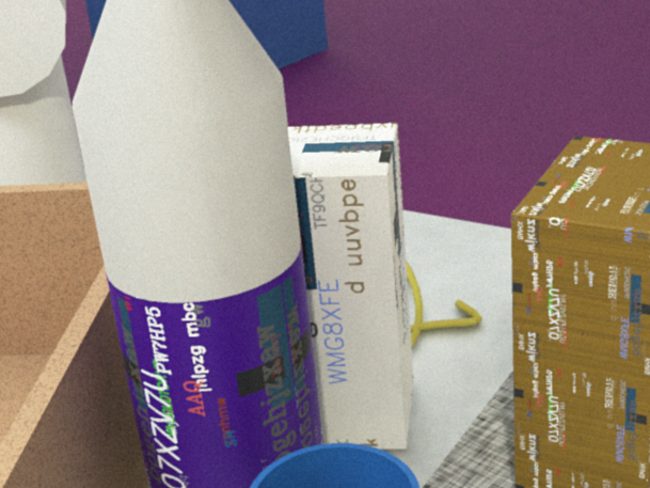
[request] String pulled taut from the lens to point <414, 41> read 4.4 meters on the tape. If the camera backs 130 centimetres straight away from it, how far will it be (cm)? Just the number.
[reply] 570
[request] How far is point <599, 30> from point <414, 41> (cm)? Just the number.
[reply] 71.8
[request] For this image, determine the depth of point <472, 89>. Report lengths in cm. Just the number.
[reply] 384
